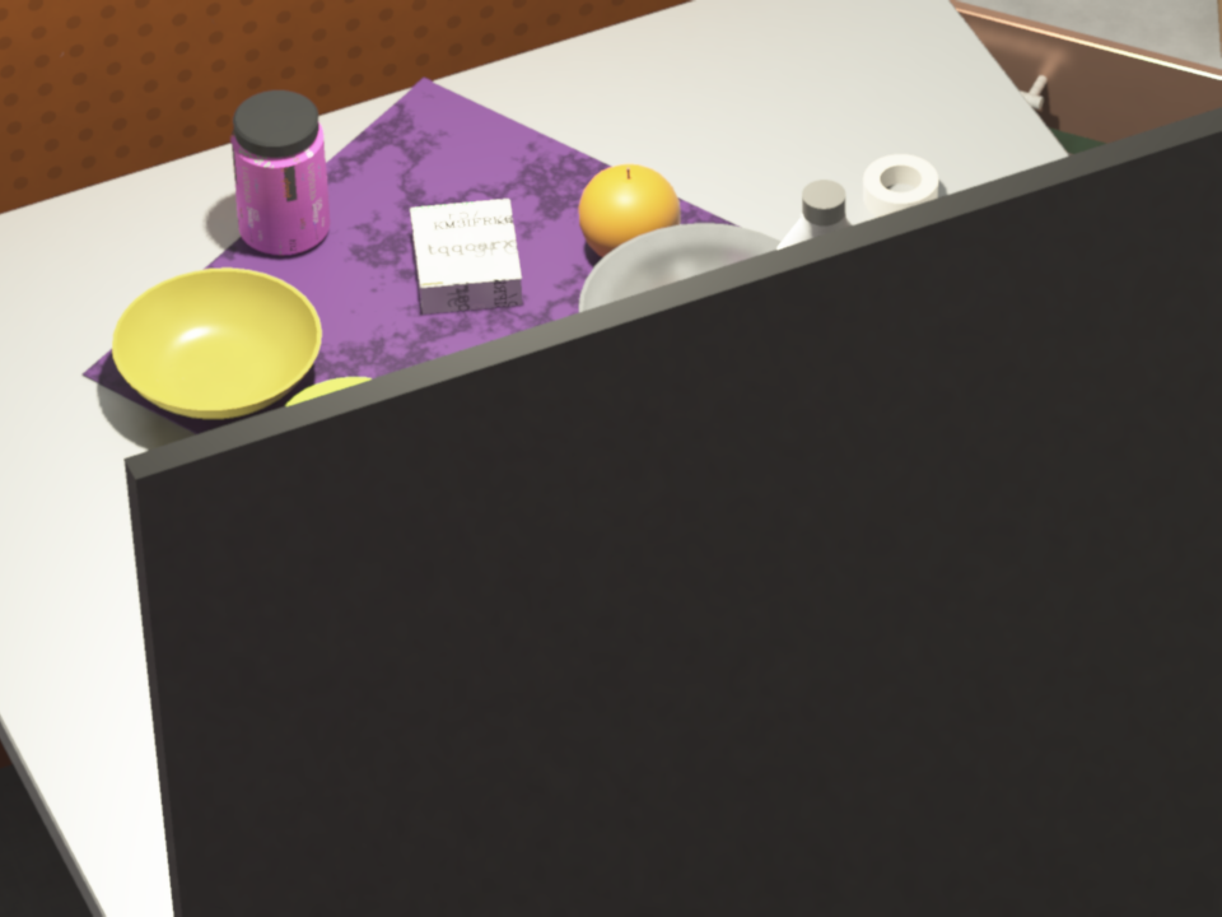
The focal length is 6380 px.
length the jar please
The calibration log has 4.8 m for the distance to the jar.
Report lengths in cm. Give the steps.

Distance from the camera = 480.0 cm (as stated)
Opposite edges: (273, 90), (286, 254)
Span in the image = sqrt((286 - 273)^2 + (254 - 90)^2) = 165 px
Actual span = distance from the camera * span in the image / focal length = 480.0 * 165 / 6380 = 12.4 cm
